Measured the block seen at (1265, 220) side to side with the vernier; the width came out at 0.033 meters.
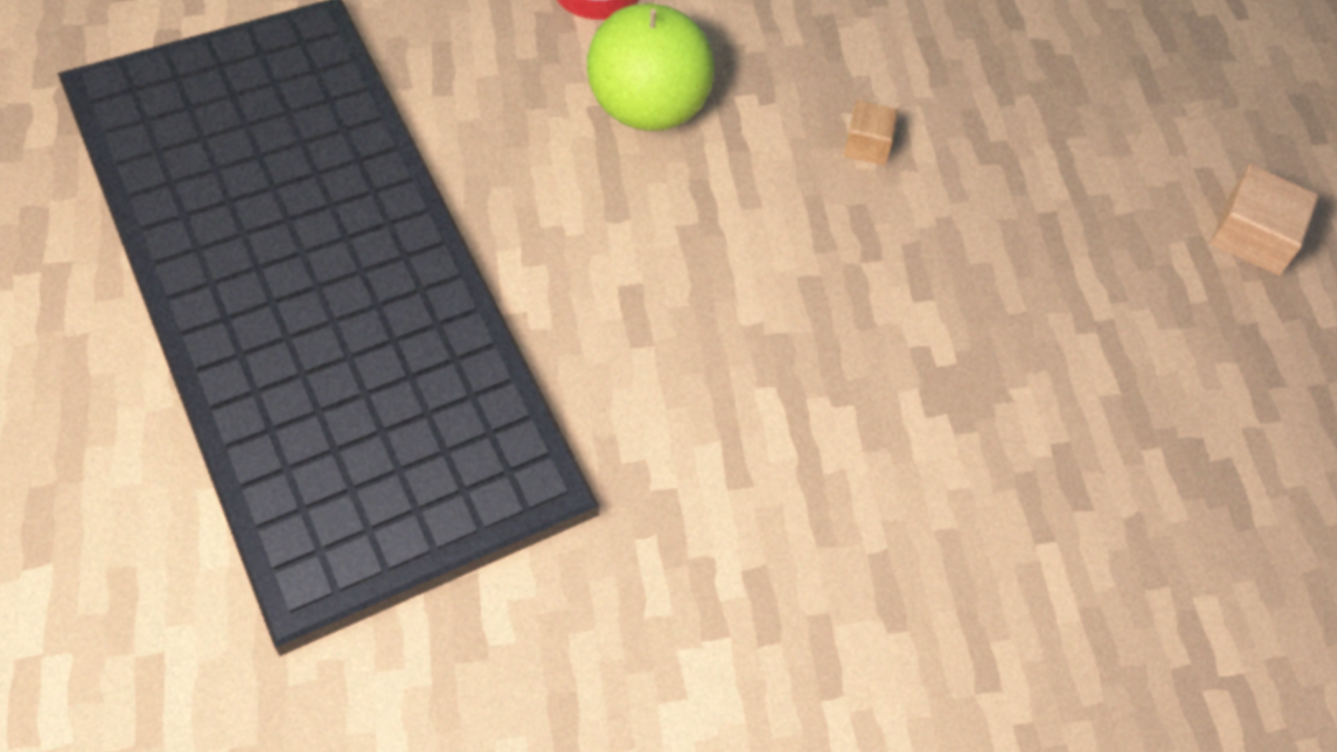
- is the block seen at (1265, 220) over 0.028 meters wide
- yes
